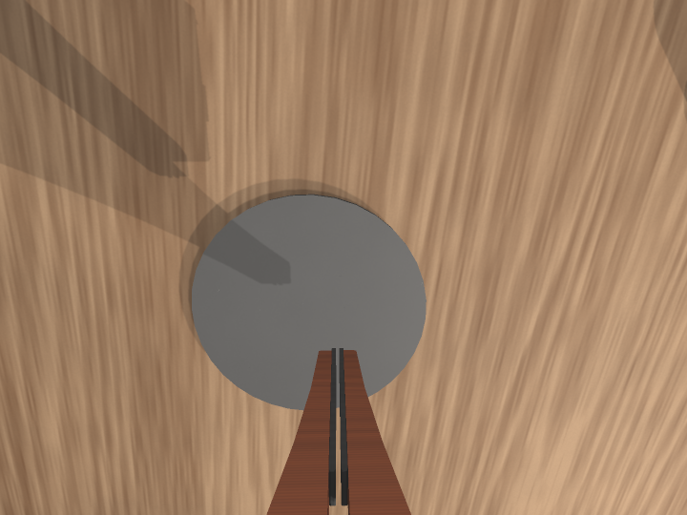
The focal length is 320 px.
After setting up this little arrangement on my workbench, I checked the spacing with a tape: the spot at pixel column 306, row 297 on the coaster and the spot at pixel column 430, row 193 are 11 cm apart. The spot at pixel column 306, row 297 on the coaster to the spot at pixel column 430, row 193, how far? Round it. 11 cm
